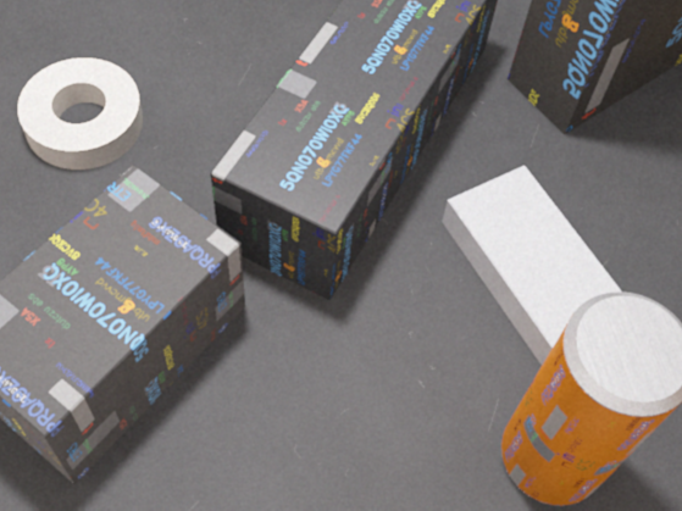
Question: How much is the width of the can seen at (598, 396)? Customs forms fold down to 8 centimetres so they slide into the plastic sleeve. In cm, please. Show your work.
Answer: Distance: about 38.5 cm
Endpoints: (548, 355), (640, 443)
Size in the image = sqrt((640 - 548)^2 + (443 - 355)^2) = 127 px
Focal length: about 940 px
True size = distance * size in the image / focal length = 38.5 * 127 / 940 = 5.2 cm
